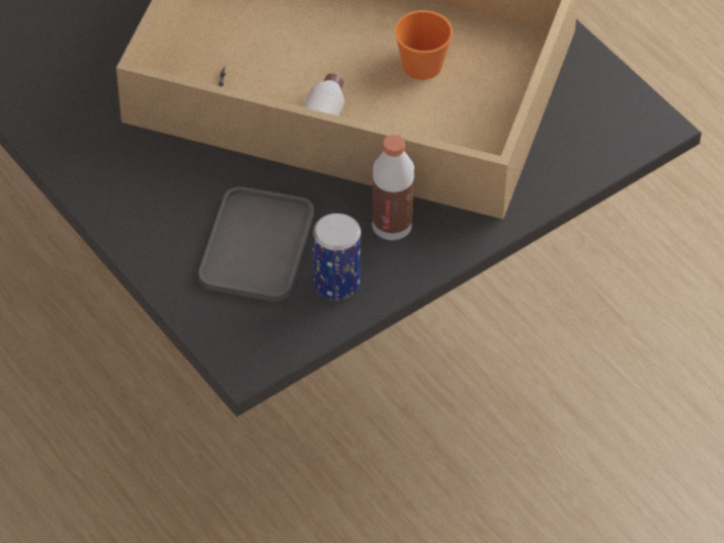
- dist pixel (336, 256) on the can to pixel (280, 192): 0.24m.
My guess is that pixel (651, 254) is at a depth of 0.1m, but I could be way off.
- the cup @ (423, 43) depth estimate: 3.99m.
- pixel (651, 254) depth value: 4.55m.
